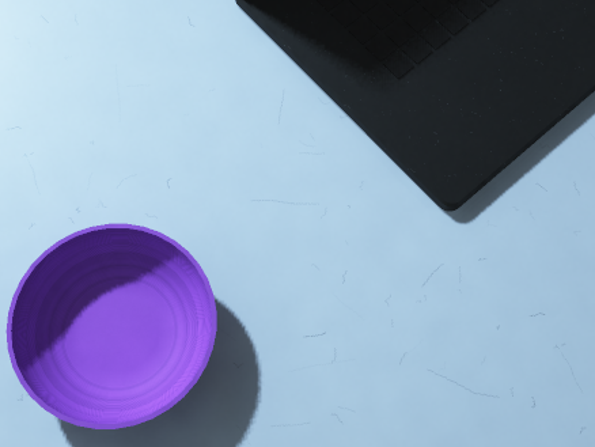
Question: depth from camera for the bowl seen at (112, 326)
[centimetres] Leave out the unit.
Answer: 54.2

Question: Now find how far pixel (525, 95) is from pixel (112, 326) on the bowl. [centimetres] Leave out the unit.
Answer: 33.6

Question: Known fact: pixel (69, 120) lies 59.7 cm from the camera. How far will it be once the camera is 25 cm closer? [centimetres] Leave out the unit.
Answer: 34.7

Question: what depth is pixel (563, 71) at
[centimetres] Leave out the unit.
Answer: 61.4

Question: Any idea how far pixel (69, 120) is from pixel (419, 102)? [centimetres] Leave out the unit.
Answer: 25.4

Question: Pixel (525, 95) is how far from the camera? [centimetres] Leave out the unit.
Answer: 60.6

